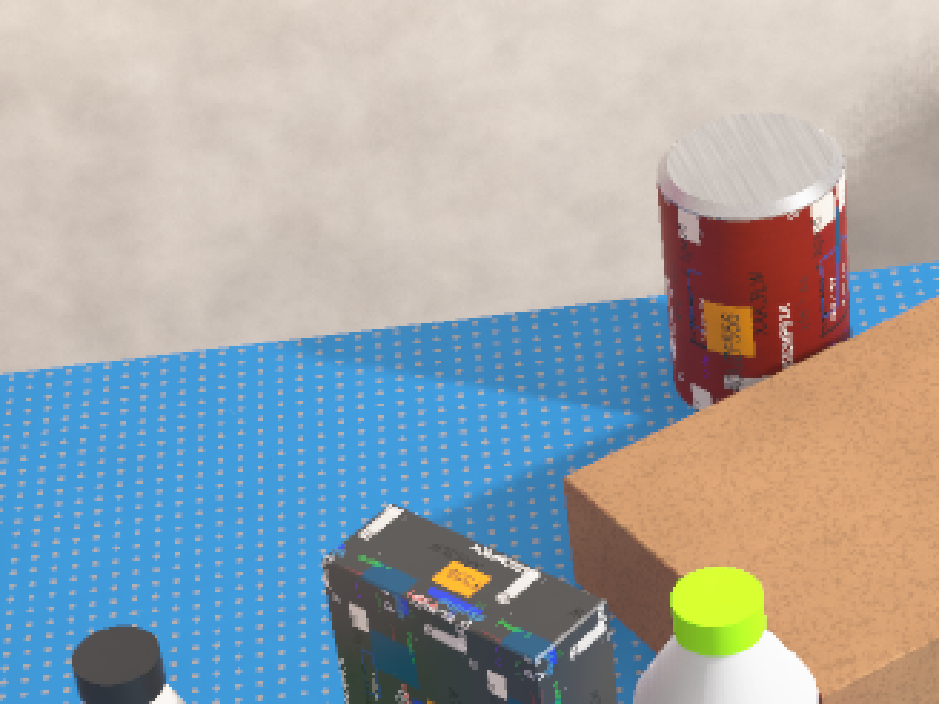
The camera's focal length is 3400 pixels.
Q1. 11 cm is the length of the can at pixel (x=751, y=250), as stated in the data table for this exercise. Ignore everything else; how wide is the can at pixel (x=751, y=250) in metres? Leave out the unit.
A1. 0.07

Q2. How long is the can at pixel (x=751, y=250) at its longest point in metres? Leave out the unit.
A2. 0.11

